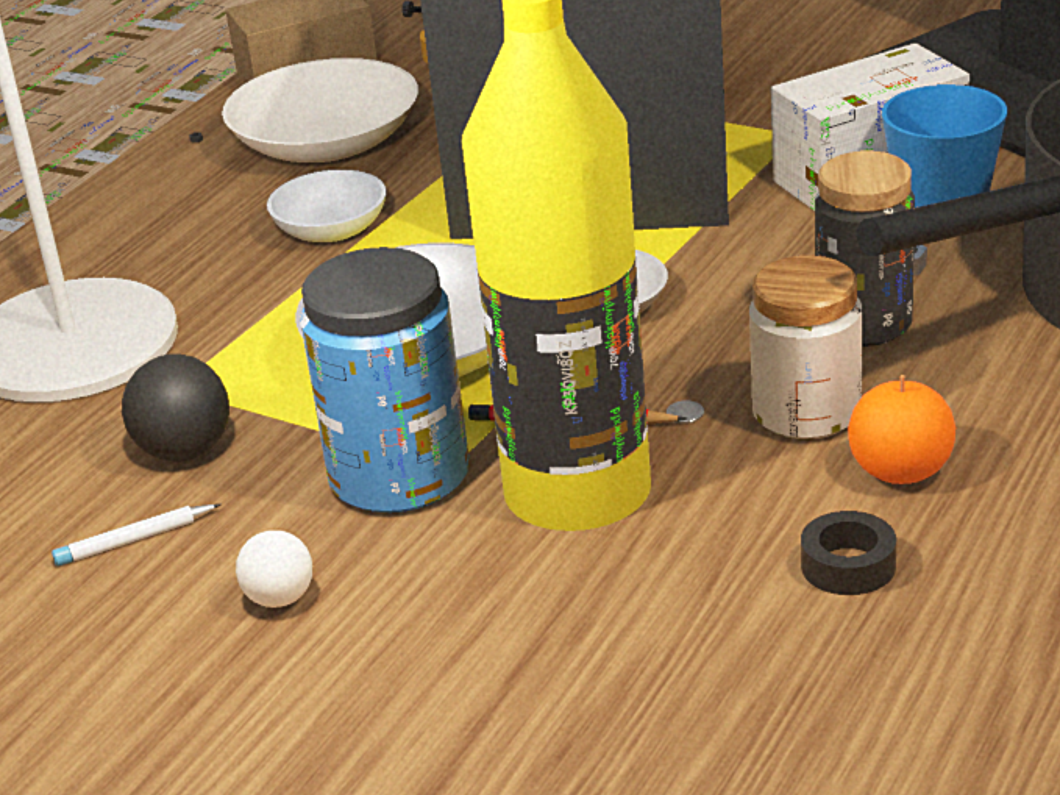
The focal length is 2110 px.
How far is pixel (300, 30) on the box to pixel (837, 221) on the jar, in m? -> approximately 0.61 m
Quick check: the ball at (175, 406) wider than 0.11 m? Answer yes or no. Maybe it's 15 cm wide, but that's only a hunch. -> no
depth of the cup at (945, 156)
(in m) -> approximately 1.41 m
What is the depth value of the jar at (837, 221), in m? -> approximately 1.3 m
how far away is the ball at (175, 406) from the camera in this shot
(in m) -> approximately 1.28 m
